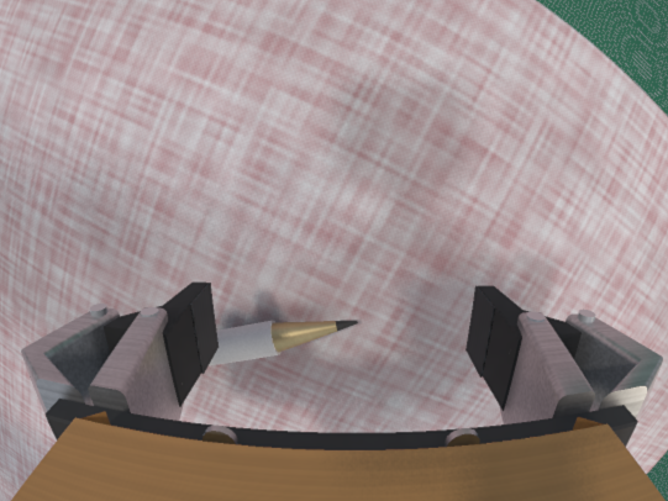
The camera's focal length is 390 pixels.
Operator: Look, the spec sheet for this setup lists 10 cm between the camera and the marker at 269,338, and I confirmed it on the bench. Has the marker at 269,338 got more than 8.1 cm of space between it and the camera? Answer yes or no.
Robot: Yes.
